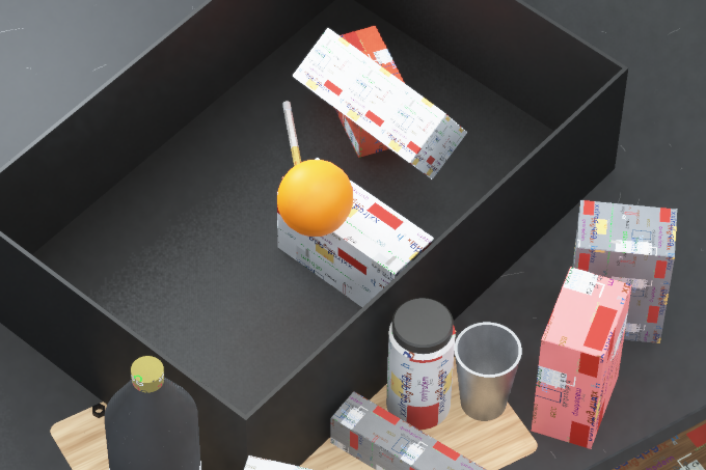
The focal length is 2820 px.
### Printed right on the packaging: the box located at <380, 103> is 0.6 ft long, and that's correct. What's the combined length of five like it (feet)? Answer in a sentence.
It works out to 3 ft.

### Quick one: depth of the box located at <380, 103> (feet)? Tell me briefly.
9.6 ft from the camera.

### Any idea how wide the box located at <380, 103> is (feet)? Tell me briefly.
0.2 ft wide.

